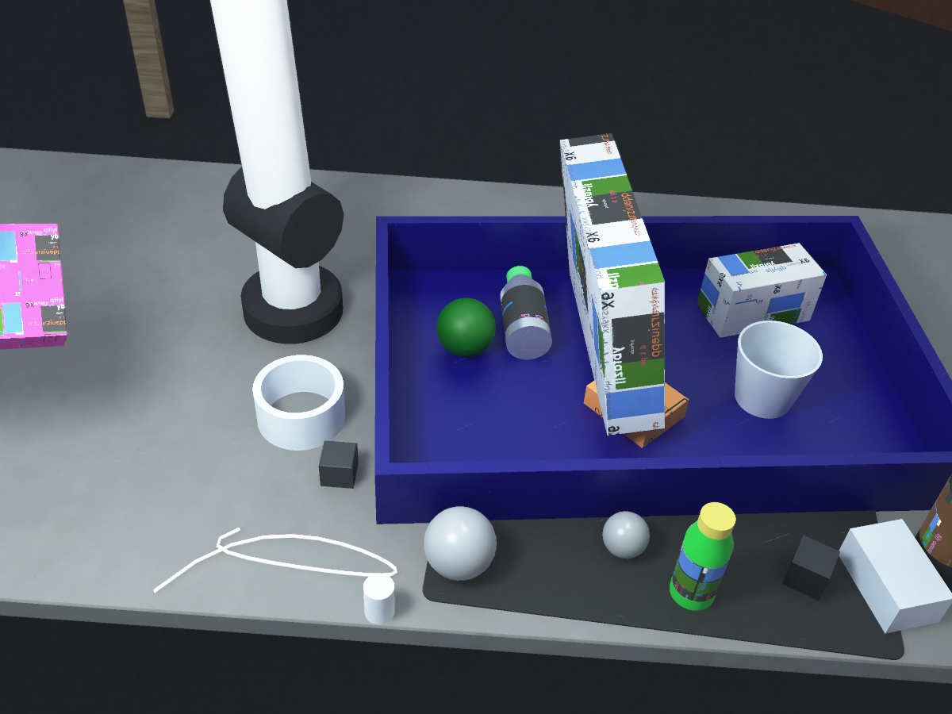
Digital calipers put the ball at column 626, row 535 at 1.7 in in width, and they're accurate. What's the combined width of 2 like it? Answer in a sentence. It works out to 3.4 in.
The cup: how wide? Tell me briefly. 3.4 in wide.
